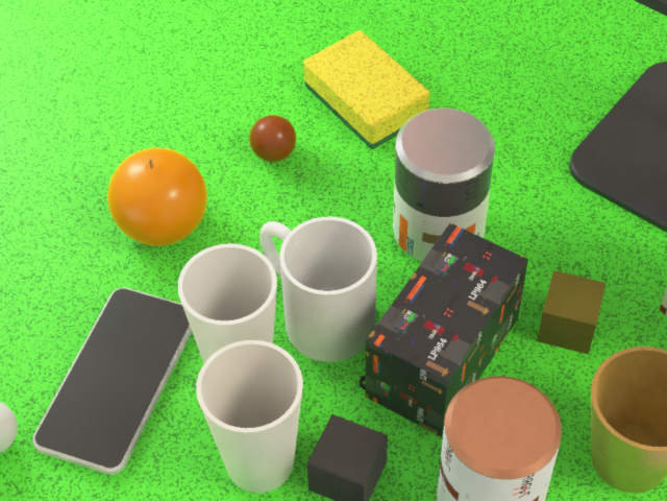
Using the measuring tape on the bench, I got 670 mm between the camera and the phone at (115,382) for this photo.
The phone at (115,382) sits 670 mm from the camera.
